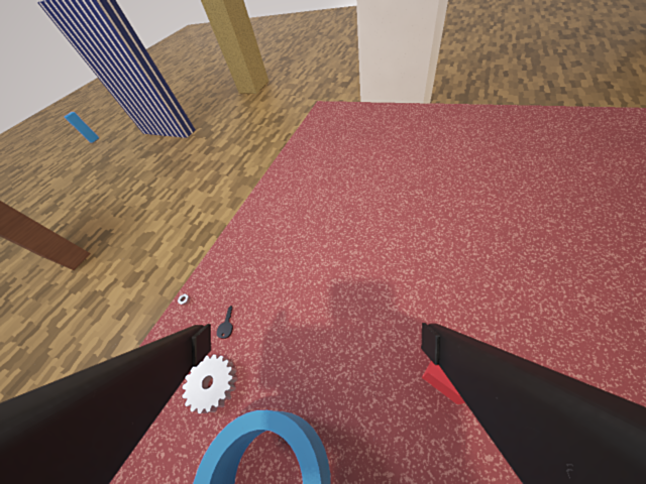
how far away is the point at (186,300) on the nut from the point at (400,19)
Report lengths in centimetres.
approx 122.5 centimeters
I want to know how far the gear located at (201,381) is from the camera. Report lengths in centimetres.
Looks like 27.4 centimeters.
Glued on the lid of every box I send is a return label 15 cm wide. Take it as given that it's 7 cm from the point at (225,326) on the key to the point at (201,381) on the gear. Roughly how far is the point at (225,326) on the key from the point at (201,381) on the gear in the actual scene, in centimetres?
It comes to 7 centimeters.
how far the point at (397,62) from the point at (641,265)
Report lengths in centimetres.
I get 123.1 centimeters.
